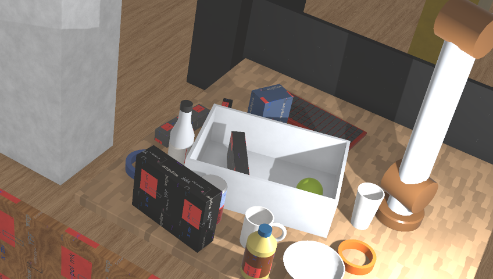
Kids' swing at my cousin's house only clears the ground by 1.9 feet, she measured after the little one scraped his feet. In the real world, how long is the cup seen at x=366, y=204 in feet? about 0.4 feet
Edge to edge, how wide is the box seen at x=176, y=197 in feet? about 0.8 feet
